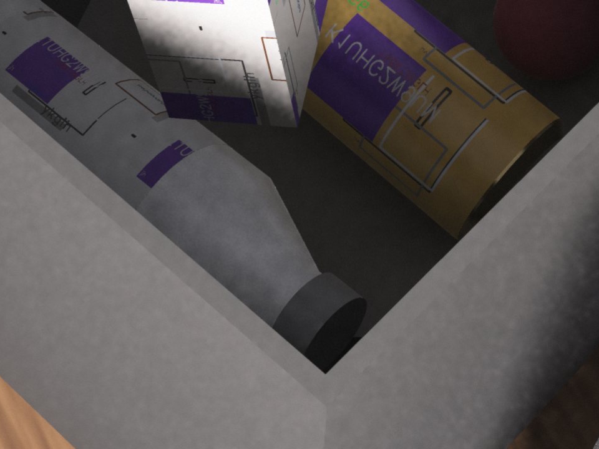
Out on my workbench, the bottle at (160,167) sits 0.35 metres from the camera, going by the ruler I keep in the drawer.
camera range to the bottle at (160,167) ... 0.35 metres
